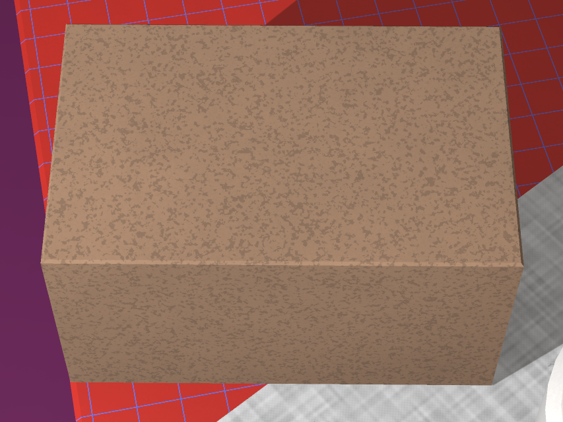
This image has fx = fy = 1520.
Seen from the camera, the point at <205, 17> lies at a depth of 563 mm.
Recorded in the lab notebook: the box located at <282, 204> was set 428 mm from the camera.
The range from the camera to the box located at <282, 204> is 428 mm.
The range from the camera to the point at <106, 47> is 458 mm.
